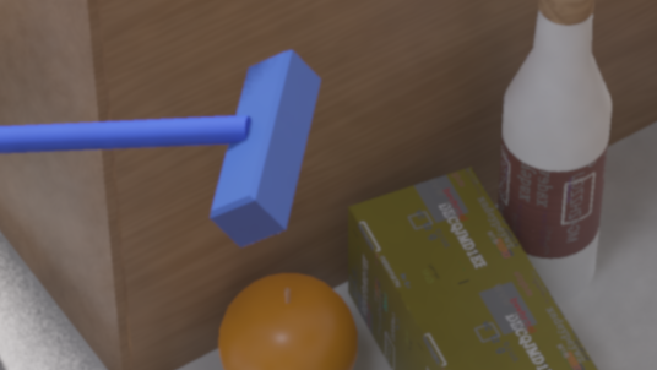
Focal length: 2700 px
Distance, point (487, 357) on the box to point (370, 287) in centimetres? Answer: 10.7
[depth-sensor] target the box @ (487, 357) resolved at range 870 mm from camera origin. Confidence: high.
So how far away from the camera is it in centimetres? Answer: 87
